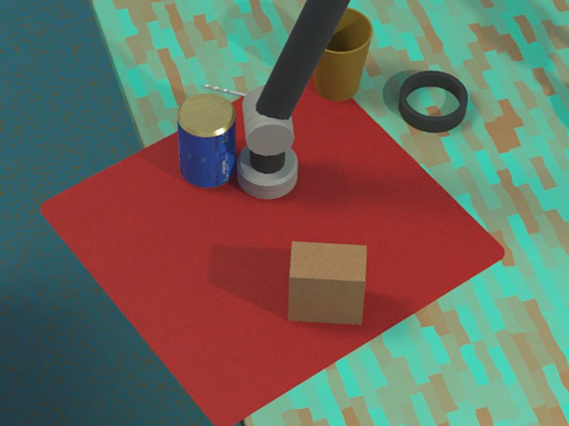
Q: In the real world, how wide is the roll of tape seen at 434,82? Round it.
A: 9 cm
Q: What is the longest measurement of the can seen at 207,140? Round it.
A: 13 cm
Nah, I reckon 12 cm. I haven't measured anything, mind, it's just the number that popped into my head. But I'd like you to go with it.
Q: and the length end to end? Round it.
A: 13 cm
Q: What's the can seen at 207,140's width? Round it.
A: 7 cm
